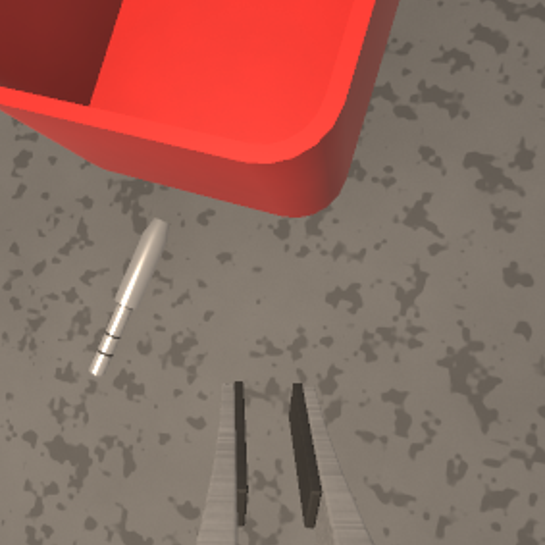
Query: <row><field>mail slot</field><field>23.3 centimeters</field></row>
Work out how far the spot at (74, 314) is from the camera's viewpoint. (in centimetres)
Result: Roughly 19.9 centimeters.
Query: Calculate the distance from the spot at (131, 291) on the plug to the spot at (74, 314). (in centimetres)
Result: About 3.3 centimeters.
